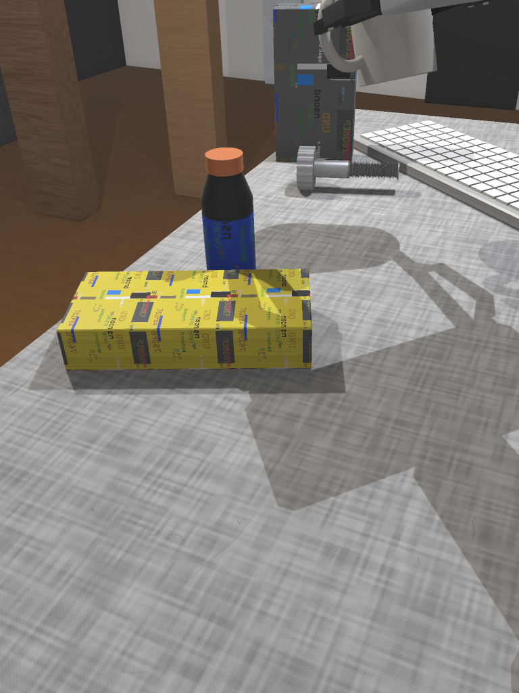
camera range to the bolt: 755 millimeters
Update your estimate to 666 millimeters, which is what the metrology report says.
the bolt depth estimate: 666 millimeters
